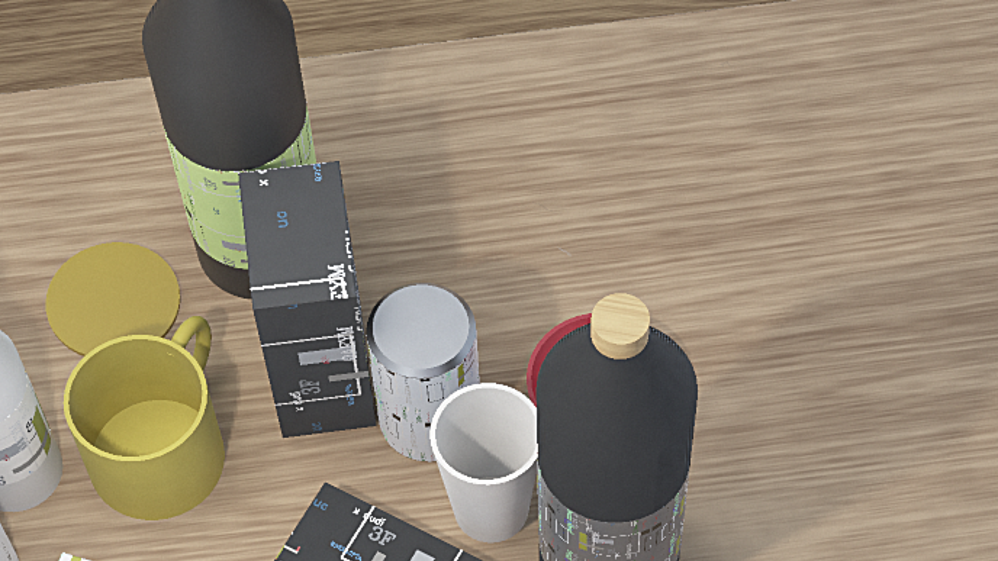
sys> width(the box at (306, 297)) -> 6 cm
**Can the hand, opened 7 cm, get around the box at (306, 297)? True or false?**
True.

